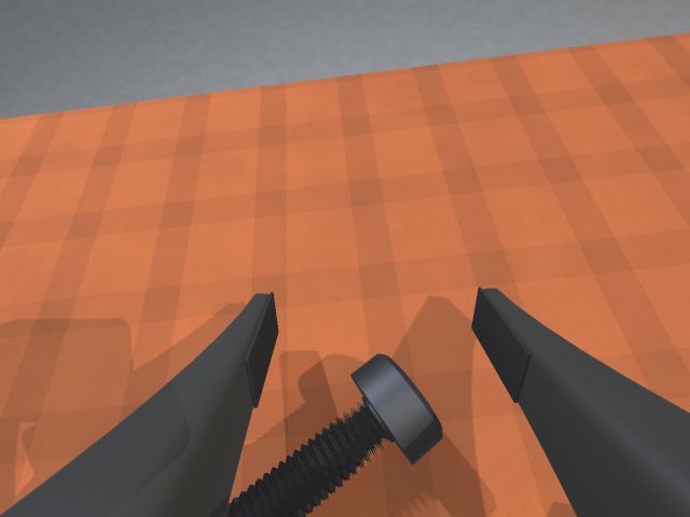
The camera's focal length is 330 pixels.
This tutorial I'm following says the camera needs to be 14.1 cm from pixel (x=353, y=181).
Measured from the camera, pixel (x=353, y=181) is 16.2 cm away.
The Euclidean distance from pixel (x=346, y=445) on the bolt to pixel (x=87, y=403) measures 10.2 cm.
